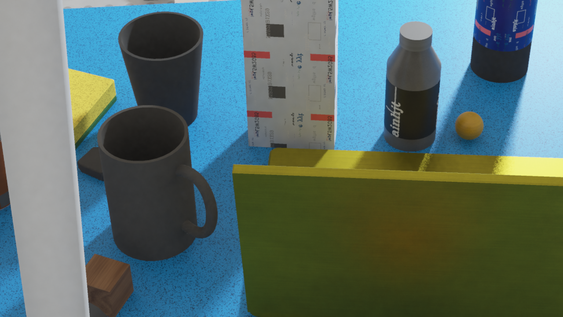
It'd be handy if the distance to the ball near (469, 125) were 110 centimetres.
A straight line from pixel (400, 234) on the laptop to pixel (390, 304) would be 9.8 centimetres long.
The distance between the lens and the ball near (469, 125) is 112.7 centimetres.
